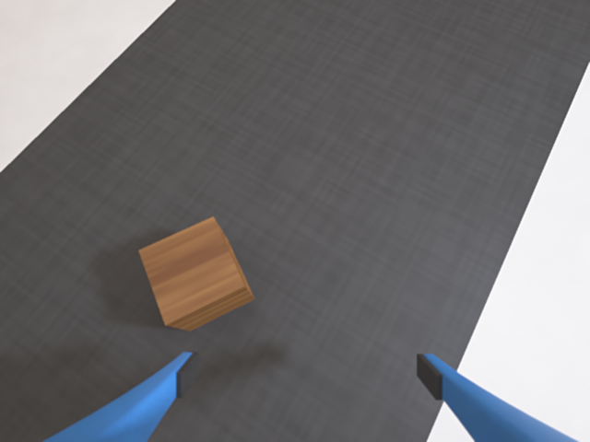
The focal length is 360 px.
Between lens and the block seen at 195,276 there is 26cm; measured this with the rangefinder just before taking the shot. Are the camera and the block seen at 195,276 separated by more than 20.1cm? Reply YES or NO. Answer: YES
